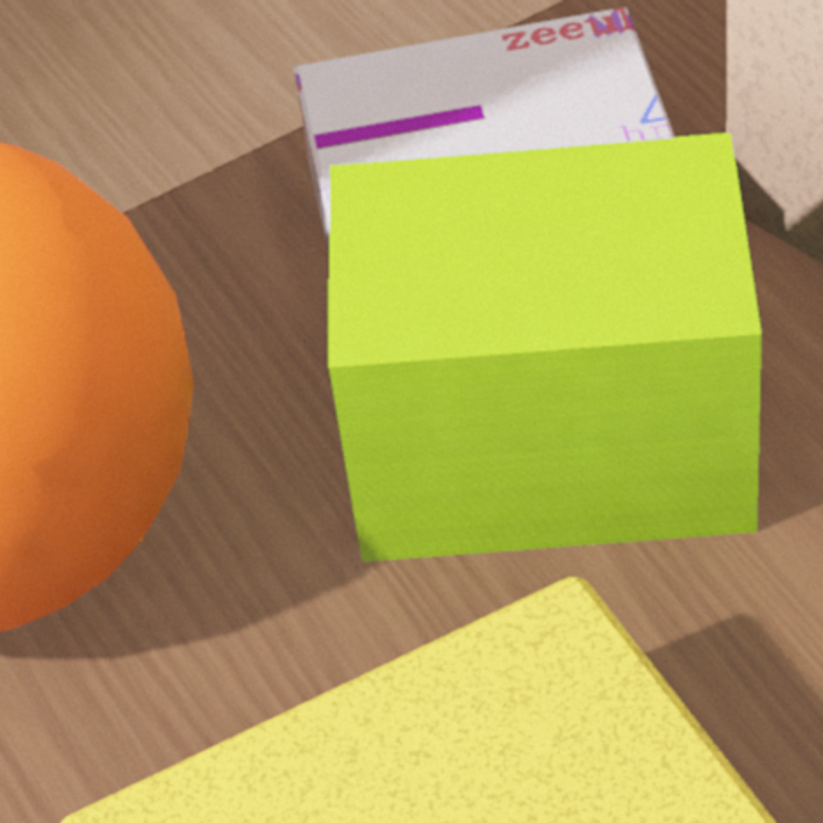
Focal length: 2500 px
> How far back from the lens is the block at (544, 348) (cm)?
37.8
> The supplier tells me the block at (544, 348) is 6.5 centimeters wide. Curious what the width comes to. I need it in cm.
6.5
